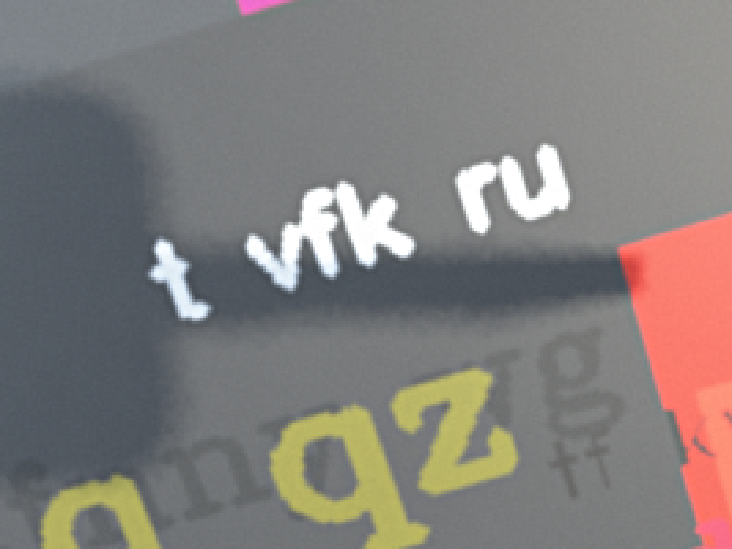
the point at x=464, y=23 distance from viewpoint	18 cm
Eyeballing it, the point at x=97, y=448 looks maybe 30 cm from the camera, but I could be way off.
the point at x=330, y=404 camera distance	20 cm
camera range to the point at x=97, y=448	20 cm
